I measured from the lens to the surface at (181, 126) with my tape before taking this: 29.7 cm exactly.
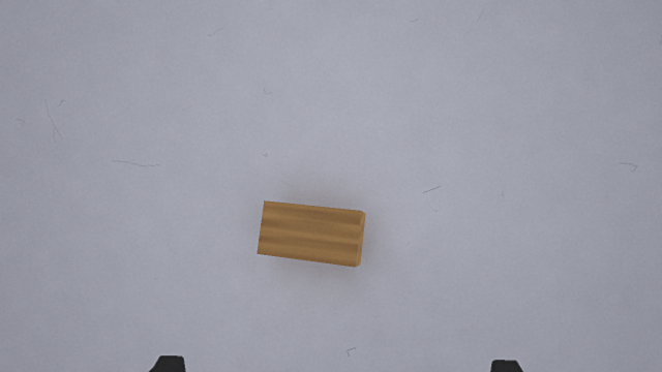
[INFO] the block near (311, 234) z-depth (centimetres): 24.1
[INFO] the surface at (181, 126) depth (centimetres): 29.7
